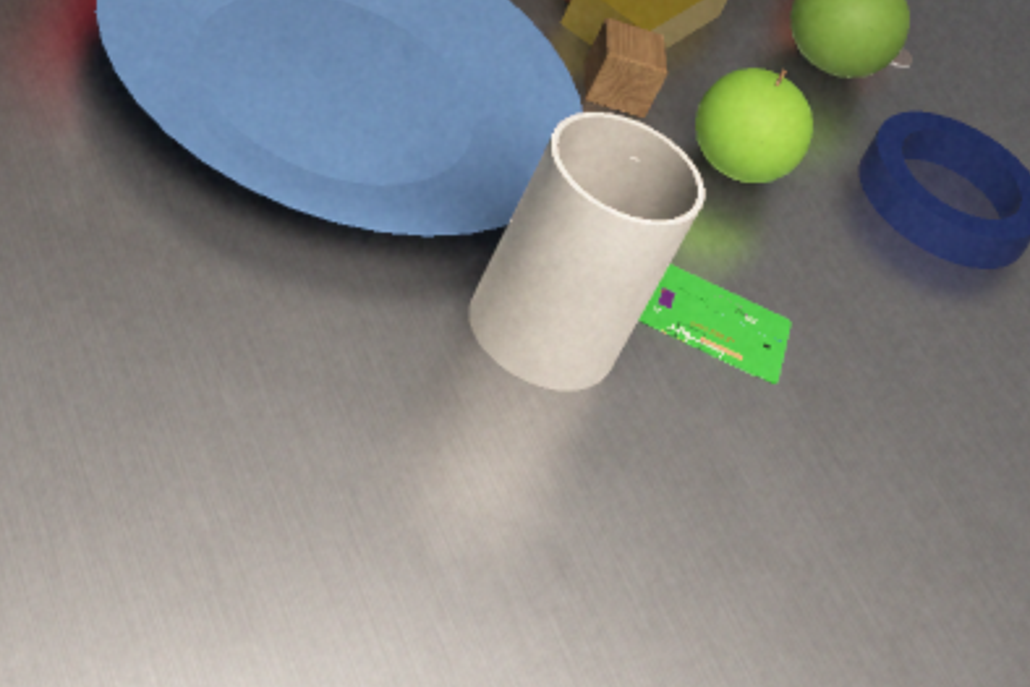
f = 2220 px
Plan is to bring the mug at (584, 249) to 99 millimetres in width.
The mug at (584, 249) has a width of 72 millimetres.
